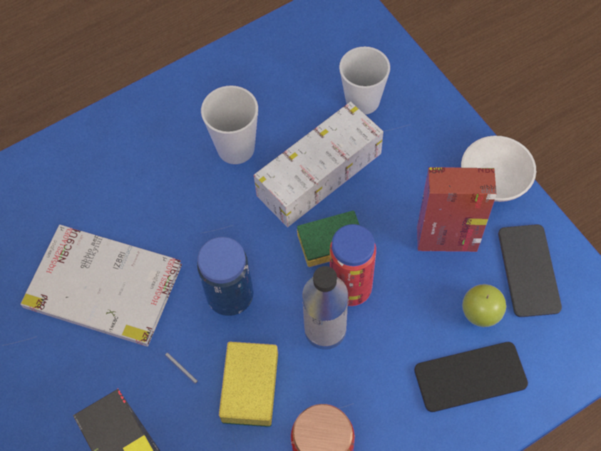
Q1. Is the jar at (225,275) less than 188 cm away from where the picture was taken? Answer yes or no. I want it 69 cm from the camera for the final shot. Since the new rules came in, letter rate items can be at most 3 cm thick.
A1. Yes

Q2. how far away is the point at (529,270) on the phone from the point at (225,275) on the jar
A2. 45 cm

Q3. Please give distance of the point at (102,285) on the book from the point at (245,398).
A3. 28 cm

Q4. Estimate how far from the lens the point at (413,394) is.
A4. 130 cm

